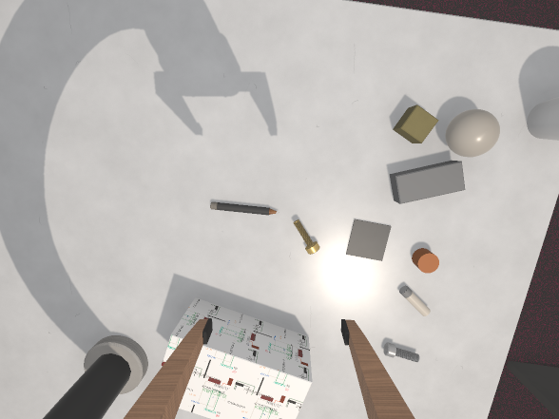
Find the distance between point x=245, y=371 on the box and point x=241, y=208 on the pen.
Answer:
I'd say 20.2cm.
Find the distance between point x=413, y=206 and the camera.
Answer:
The depth is 41.4cm.
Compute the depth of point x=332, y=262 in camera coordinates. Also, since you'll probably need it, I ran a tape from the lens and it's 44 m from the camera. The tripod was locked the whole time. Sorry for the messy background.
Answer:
That 44 m doesn't fit this picture. I'd estimate 43.6cm.
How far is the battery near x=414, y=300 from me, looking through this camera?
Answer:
Maybe 42.6cm.
